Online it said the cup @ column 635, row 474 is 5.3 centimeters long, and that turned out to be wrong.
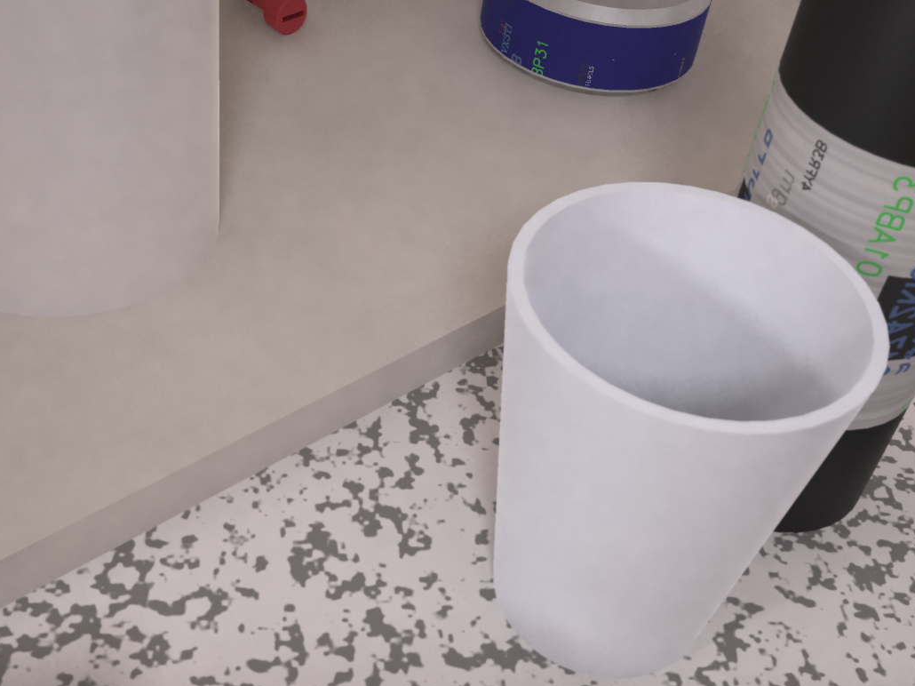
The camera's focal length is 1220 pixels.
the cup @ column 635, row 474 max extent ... 10.9 centimeters
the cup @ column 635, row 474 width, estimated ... 6.9 centimeters
